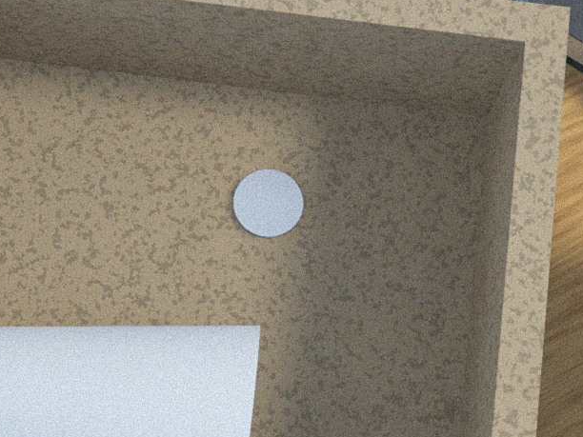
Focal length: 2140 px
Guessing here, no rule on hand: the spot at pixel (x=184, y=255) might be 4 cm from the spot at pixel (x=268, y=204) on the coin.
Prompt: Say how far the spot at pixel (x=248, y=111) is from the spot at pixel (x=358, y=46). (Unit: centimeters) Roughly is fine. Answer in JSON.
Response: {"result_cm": 6}

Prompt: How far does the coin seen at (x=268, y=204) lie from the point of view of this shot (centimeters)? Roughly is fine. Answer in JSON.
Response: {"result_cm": 67}

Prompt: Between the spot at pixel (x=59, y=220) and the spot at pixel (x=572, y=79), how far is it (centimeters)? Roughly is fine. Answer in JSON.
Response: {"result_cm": 17}

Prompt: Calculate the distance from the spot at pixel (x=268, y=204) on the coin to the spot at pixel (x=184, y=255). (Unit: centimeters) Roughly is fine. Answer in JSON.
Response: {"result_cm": 3}

